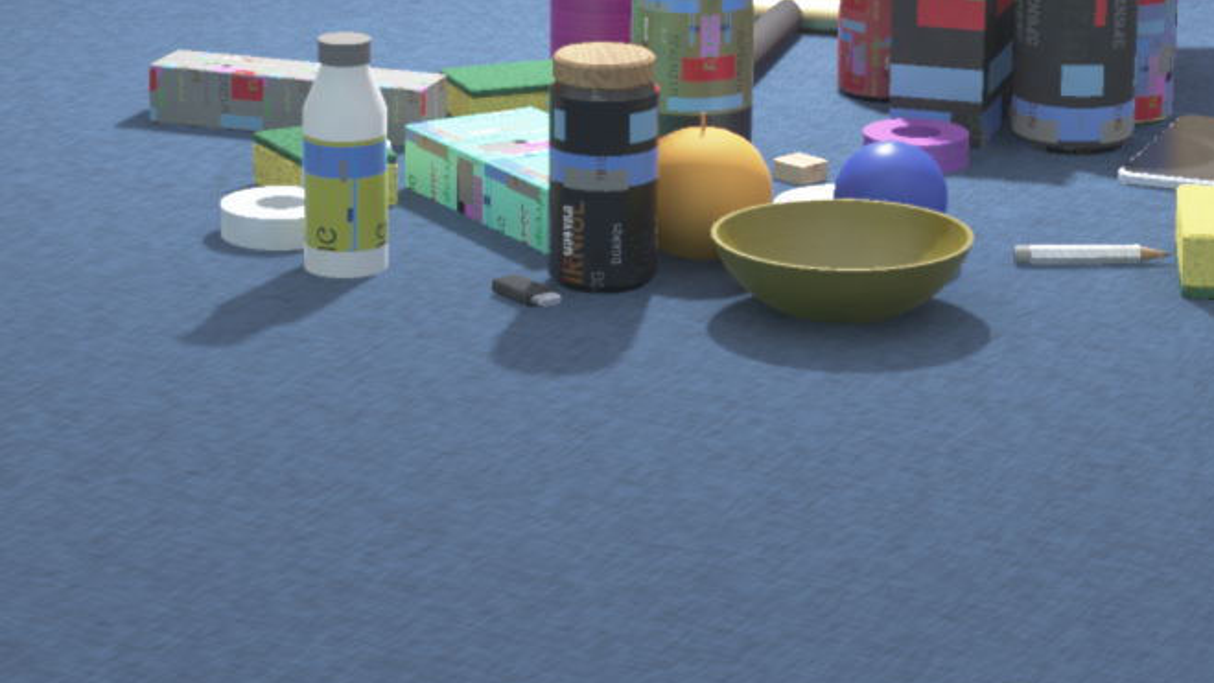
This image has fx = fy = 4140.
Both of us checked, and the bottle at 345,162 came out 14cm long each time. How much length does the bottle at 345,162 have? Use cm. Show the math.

True span ≈ 14.0 cm (as stated)
So the length is 14.0 cm.
